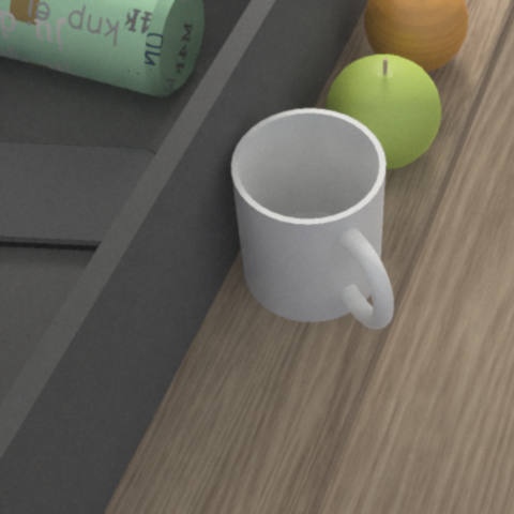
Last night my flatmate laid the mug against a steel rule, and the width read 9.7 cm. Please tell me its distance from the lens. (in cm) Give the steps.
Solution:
Actual size ≈ 9.7 cm (your figure)
Edges: (238, 225), (382, 216)
Size in pixels = √((382 - 238)² + (225 - 216)²) = 144 px
Focal length ≈ 1060 px
Distance = focal length · actual size / size in pixels = 1060 · 9.7 / 144 = 71.4 cm
